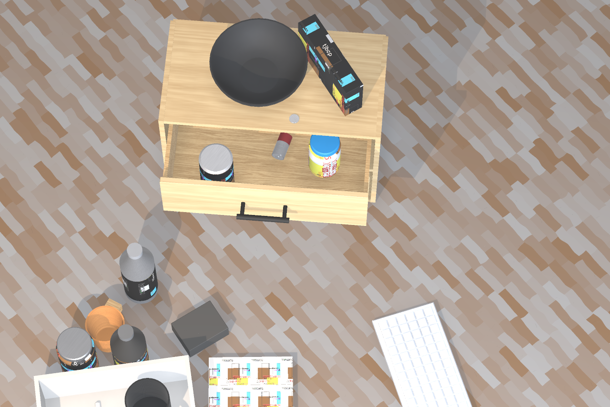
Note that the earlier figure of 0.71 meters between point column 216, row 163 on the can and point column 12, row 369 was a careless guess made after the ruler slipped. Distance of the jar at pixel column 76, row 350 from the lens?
4.1 meters
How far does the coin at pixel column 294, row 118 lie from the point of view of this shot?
4.11 meters
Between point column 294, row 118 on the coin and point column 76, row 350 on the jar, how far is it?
0.61 meters
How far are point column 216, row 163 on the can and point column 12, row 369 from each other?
0.59 meters
